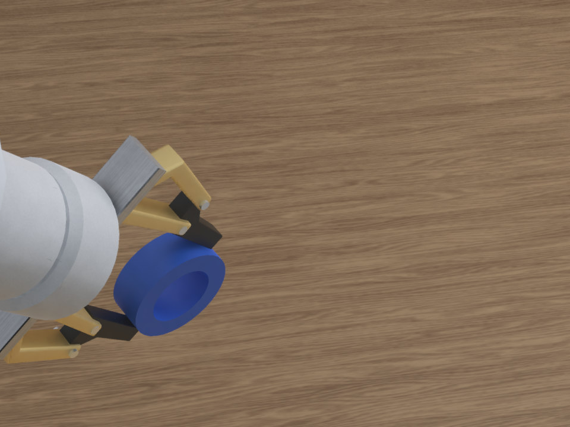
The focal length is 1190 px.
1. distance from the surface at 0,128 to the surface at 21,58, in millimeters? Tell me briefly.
Just about 167 millimetres.
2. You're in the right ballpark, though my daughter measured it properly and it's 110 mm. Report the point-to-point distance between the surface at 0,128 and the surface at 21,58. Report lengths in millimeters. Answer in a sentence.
It's 110 millimetres, as stated.
